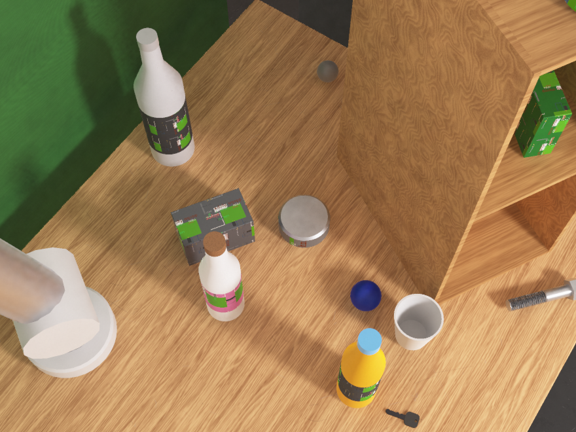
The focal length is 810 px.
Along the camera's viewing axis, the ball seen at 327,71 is 57.5 inches out.
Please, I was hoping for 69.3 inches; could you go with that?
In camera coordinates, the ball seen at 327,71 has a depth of 57.5 inches.
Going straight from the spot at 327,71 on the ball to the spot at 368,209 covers 10.7 inches.
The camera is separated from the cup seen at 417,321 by 50.4 inches.
